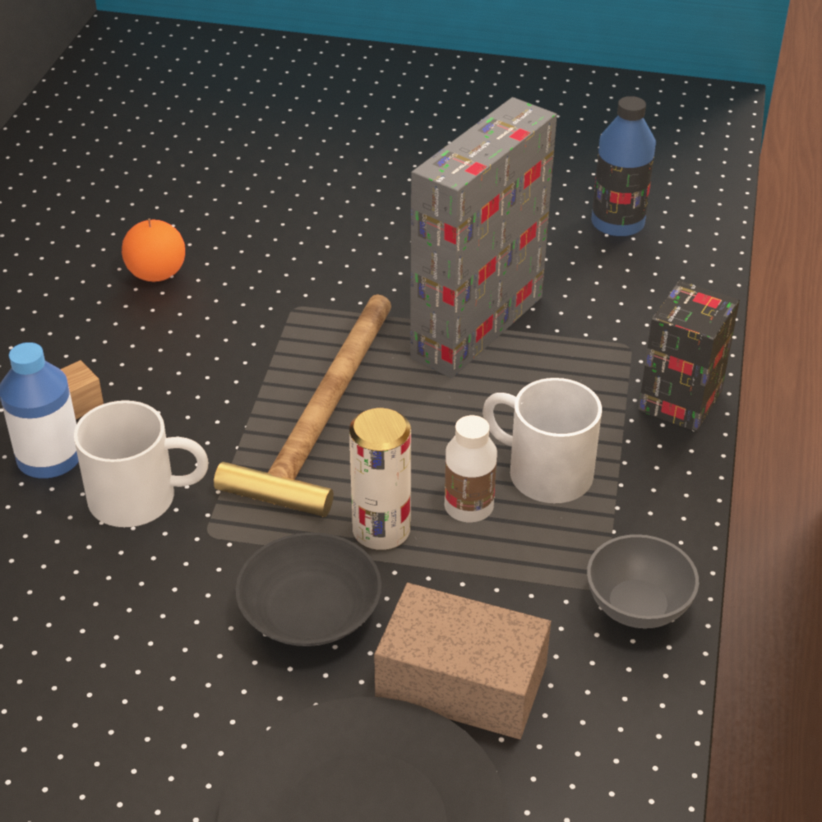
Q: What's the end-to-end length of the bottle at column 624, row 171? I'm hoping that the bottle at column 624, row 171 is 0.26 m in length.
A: 0.16 m
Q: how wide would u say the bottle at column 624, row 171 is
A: 0.06 m
